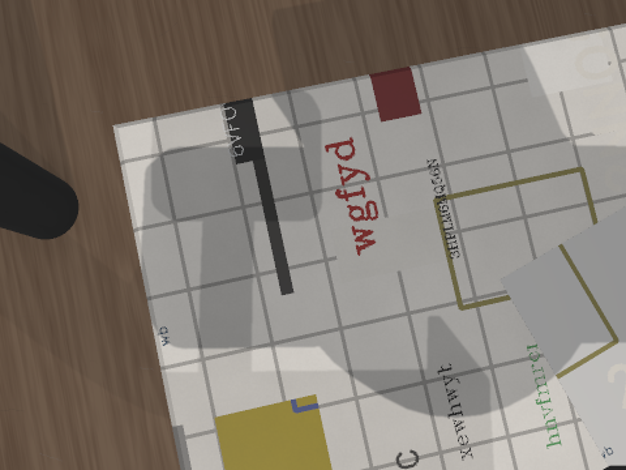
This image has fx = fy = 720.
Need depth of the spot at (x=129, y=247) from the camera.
About 1016mm
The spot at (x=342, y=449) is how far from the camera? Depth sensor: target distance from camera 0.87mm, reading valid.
0.87mm can't be right. It looks like about 260mm.
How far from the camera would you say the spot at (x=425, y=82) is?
About 276mm
